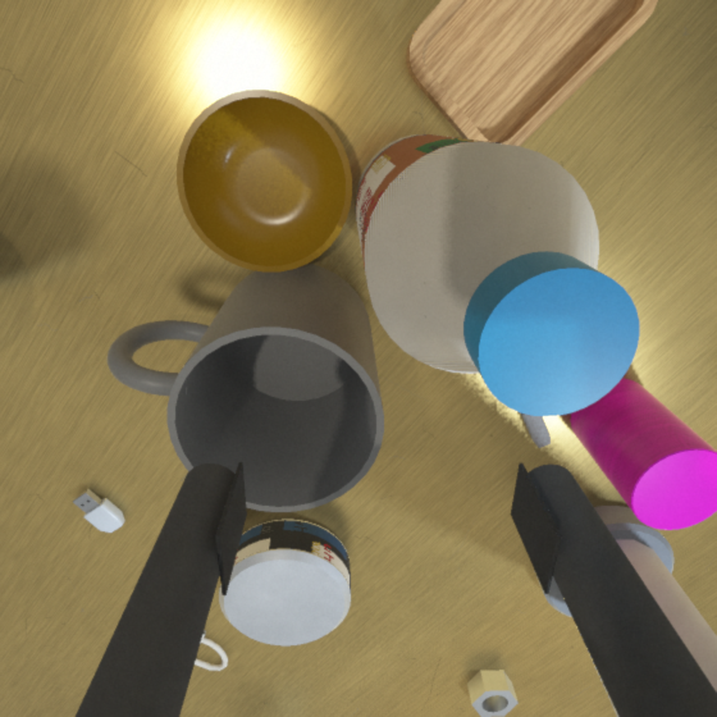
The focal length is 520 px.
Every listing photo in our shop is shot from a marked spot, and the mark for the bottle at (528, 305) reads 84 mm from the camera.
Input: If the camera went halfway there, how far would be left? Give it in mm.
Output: 42 mm
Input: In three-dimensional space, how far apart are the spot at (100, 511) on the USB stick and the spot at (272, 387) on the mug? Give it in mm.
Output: 128 mm
